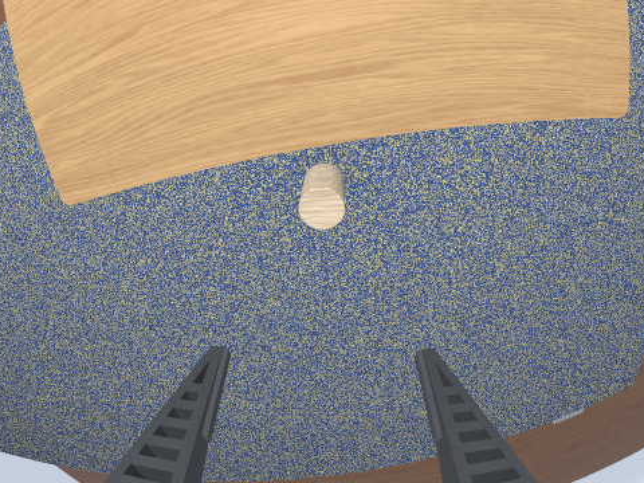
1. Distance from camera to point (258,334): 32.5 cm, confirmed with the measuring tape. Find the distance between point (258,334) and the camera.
The camera sees point (258,334) at a depth of 32.5 cm.
